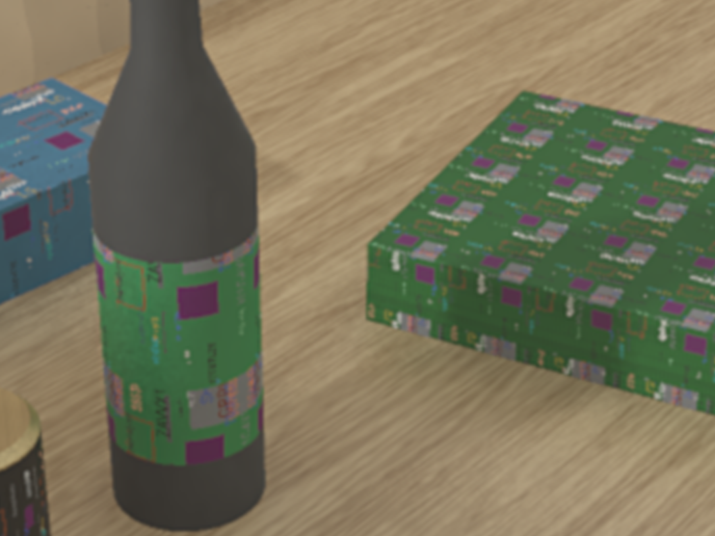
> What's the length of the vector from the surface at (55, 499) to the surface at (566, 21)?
I get 65 centimeters.
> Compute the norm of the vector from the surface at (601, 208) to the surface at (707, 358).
Around 14 centimeters, point to point.
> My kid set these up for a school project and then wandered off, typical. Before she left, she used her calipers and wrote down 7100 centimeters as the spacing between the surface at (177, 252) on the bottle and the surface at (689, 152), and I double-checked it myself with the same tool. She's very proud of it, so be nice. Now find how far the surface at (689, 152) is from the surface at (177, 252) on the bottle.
It looks closer to 42 centimeters, so I'd double-check that 7100 centimeters.
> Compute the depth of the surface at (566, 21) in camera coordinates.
148 centimeters.
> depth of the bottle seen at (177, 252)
It's roughly 88 centimeters from the lens.
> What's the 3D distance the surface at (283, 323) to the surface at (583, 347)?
Just about 17 centimeters.
